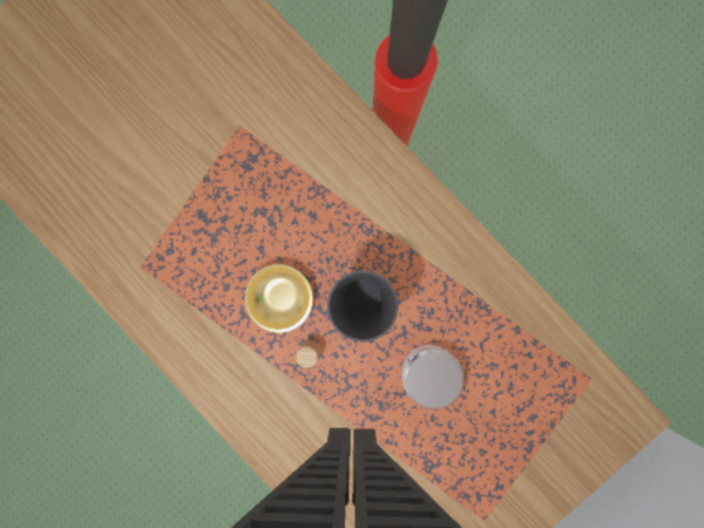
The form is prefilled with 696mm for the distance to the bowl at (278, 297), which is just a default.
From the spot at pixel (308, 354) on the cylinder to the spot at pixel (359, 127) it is 339mm.
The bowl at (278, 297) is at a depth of 508mm.
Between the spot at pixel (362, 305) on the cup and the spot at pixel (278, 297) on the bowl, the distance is 127mm.
